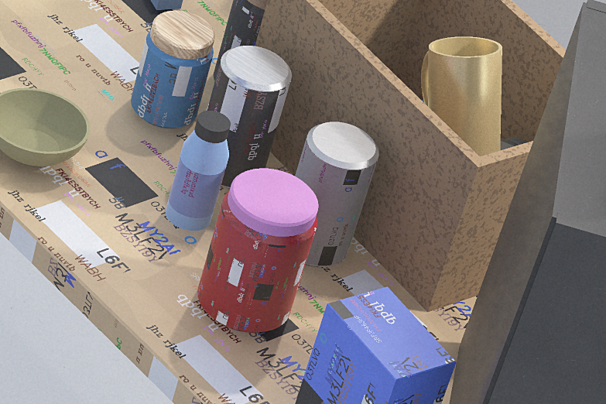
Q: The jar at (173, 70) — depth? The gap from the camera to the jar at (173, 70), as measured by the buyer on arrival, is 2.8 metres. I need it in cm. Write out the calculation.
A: Distance from the camera = 280.0 cm (given)
Answer: 280.0 cm
